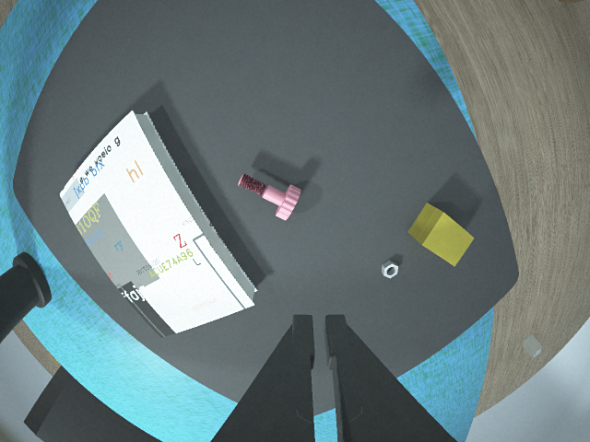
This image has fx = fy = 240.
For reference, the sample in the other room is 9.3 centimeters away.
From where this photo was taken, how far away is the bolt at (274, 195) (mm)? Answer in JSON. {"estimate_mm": 159}
